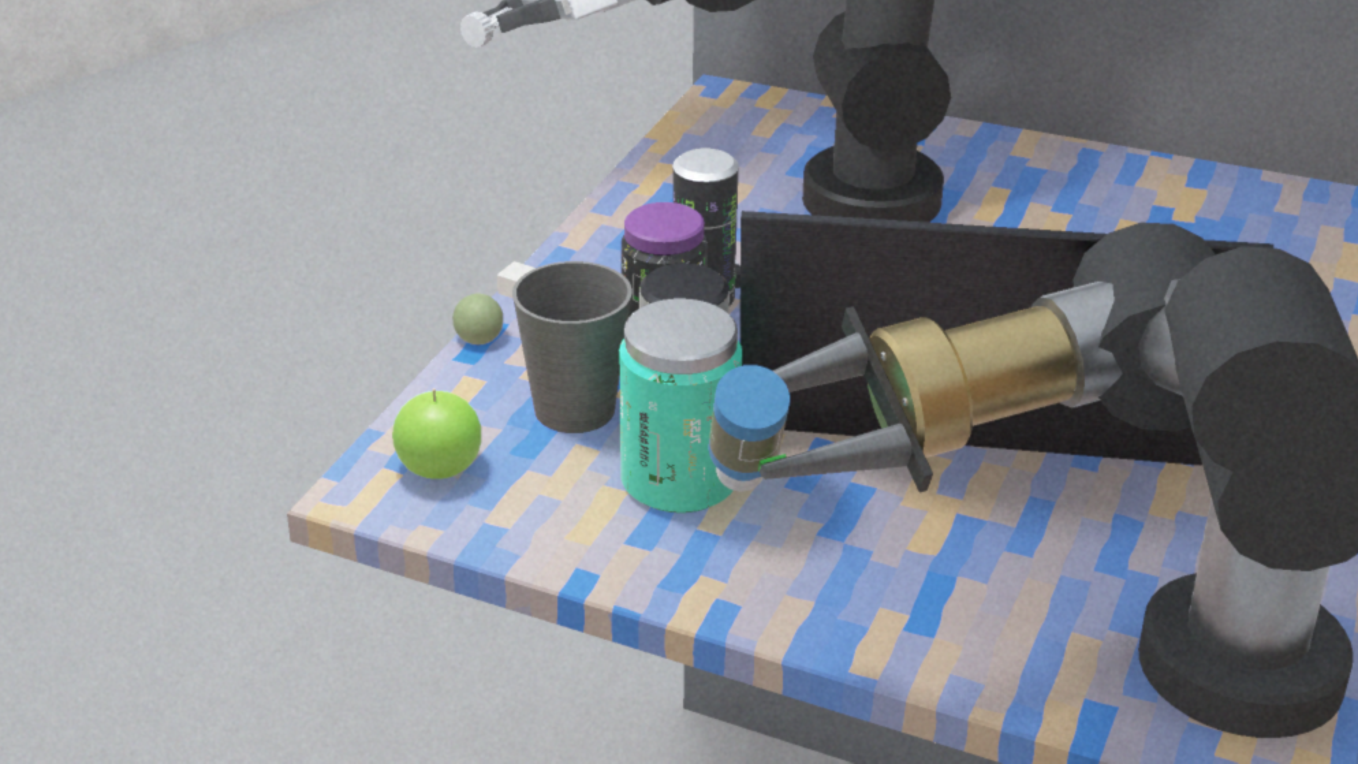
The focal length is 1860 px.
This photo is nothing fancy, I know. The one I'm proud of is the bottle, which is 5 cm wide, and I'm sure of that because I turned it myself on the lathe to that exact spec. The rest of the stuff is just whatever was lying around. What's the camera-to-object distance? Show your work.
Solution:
True span = 5.0 cm (given)
Edge pixels: (713, 422), (781, 434)
Span in the image = sqrt((781 - 713)^2 + (434 - 422)^2) = 69 px
Distance = focal length * true span / span in the image = 1860 * 5.0 / 69 = 134.8 cm
